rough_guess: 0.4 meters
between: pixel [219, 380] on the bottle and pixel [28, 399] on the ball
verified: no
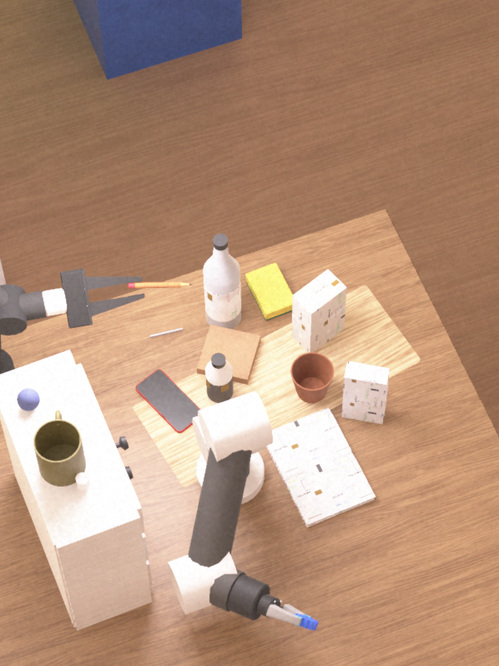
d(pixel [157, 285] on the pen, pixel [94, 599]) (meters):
0.6
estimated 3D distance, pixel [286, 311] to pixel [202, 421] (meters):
0.5
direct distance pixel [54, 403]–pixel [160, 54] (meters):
2.2
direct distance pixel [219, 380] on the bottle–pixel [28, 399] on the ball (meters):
0.5
